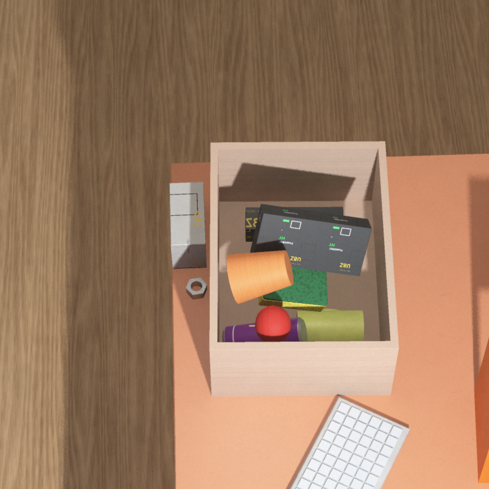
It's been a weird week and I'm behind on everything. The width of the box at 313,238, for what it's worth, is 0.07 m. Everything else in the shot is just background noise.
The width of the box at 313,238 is 0.07 m.
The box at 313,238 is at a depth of 1.86 m.
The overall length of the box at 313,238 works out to 0.14 m.
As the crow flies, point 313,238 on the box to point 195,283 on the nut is 0.19 m.
